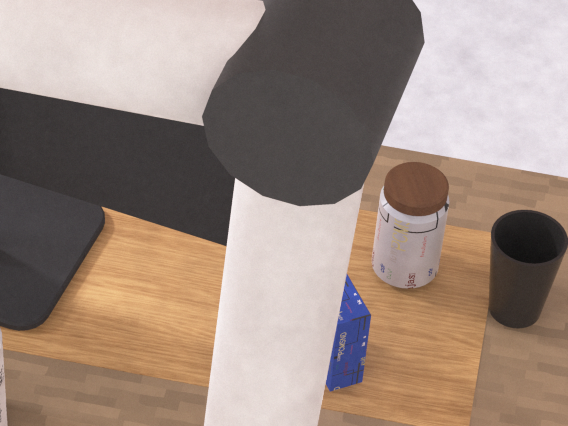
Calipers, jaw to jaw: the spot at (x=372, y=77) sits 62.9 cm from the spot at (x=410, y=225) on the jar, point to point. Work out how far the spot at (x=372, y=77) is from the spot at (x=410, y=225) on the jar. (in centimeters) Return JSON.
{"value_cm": 62.9}
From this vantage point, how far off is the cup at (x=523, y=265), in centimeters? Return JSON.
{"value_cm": 145.2}
